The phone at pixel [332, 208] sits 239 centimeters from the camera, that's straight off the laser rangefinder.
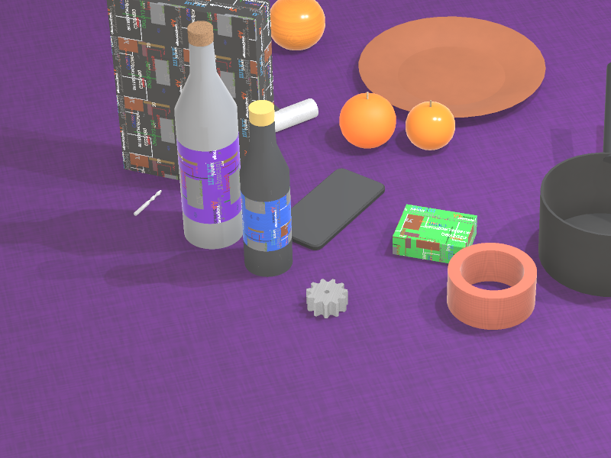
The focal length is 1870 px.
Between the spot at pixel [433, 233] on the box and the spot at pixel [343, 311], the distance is 16 centimeters.
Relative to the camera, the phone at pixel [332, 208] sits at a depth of 239 centimeters.
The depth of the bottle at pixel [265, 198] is 222 centimeters.
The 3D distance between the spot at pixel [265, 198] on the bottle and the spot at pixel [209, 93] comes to 14 centimeters.
